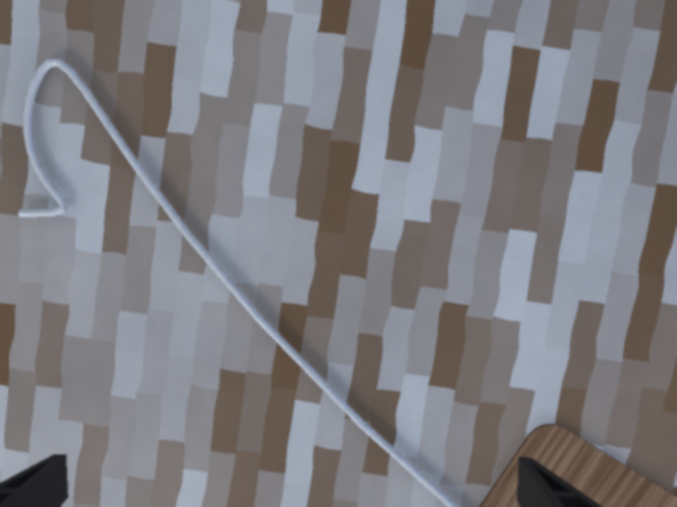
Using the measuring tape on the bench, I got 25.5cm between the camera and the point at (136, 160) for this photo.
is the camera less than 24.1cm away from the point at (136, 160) no
